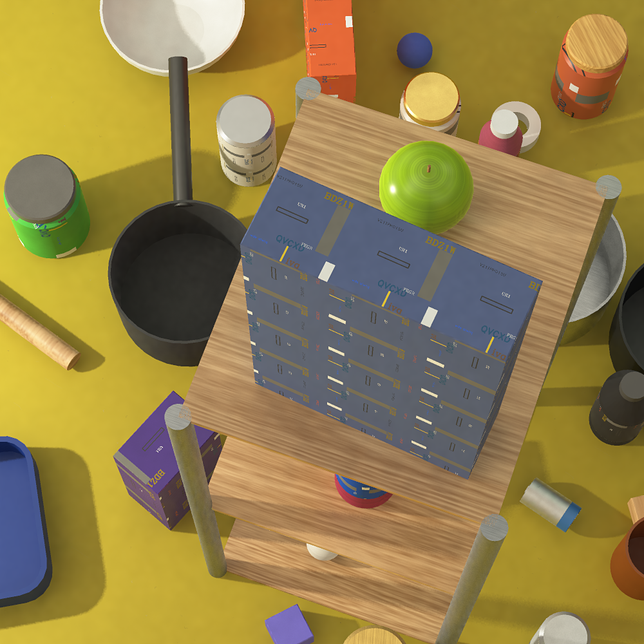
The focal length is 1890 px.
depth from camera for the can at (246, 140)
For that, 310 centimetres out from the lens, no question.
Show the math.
Distance from the camera = 310.0 cm (given)
Answer: 310.0 cm
